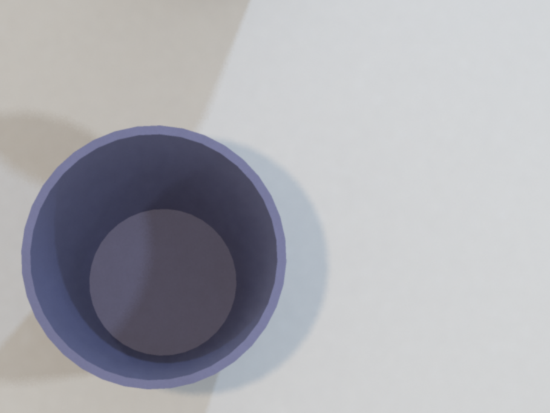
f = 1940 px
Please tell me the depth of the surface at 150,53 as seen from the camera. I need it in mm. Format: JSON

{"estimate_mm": 748}

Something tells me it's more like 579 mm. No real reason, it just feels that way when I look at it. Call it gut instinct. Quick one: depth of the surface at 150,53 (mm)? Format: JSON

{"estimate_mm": 748}

